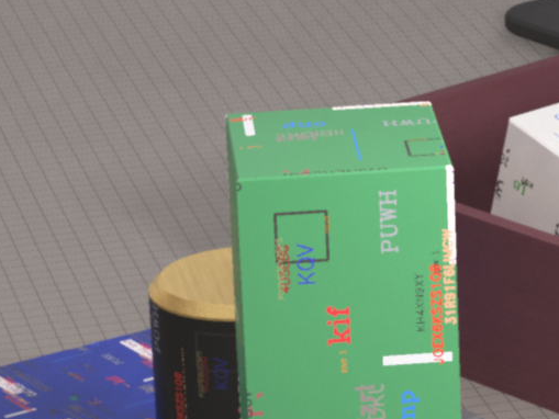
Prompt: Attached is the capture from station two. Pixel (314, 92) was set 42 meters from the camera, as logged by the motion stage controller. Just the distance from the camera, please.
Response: That 42 meters doesn't fit this picture. I'd estimate 2.1 meters.

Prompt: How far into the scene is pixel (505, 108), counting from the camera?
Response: Around 1.86 meters.

